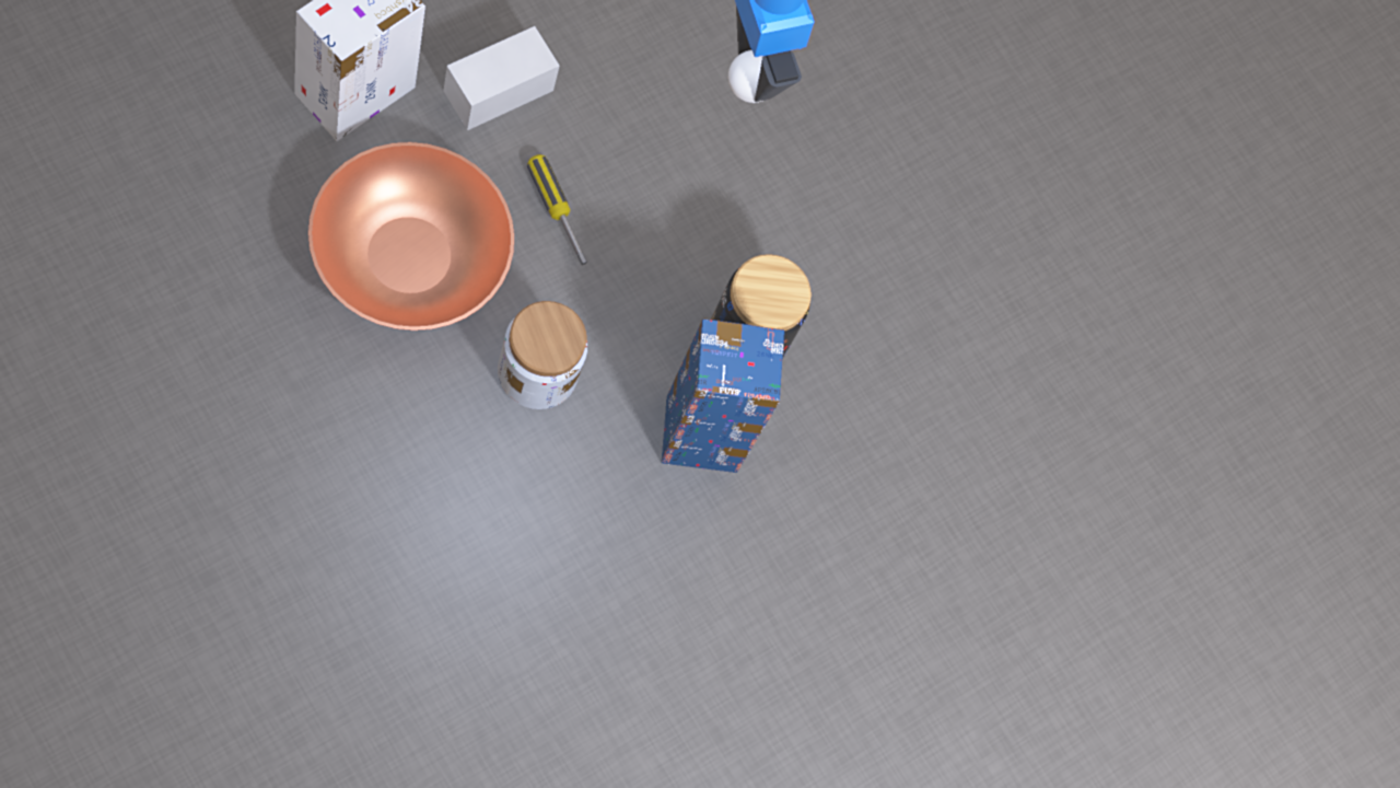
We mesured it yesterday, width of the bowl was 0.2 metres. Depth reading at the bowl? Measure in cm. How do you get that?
True size ≈ 20.0 cm (as stated)
Endpoints: (308, 236), (513, 236)
Size in pixels = 513 - 308 = 205 px
Focal length ≈ 2310 px
Depth = focal length · true size / size in pixels = 2310 · 20.0 / 205 = 225.4 cm
